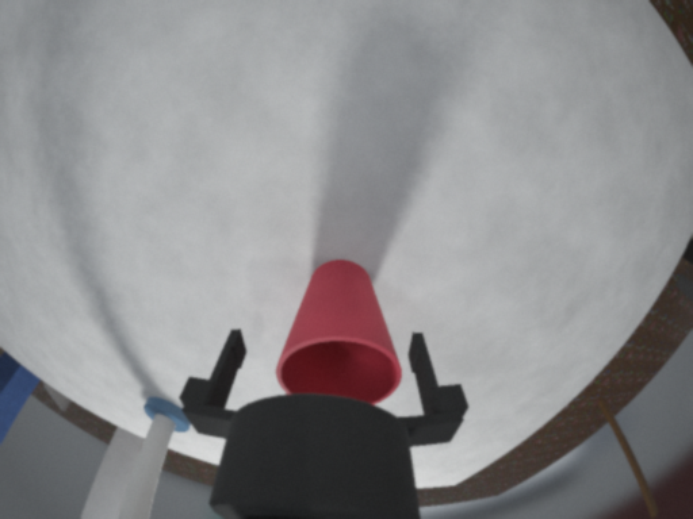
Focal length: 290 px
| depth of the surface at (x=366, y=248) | 0.233 m |
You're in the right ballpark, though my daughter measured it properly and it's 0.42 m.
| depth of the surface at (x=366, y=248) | 0.42 m |
